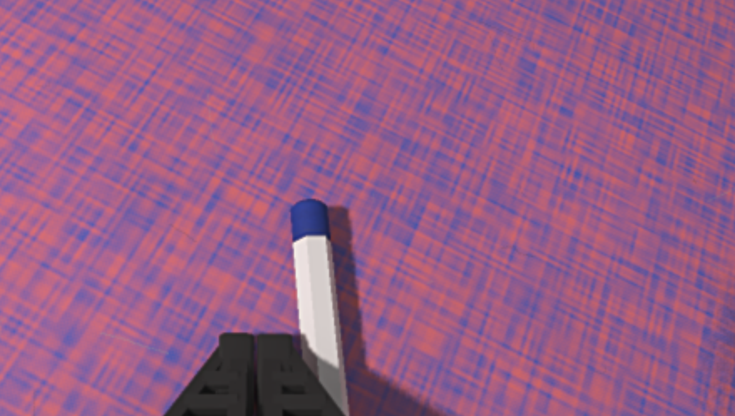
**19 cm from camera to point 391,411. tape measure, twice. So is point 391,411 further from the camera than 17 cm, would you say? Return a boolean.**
true

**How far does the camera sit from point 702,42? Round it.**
The camera sees point 702,42 at a depth of 29 cm.

